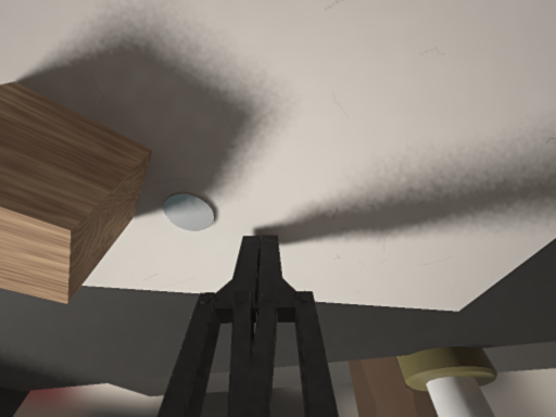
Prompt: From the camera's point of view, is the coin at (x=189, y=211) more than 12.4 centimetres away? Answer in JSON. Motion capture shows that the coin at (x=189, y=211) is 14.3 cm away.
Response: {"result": true}

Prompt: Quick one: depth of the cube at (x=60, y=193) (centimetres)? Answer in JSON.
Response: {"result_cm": 7.9}

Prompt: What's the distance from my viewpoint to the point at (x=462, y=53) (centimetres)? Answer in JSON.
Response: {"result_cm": 8.9}

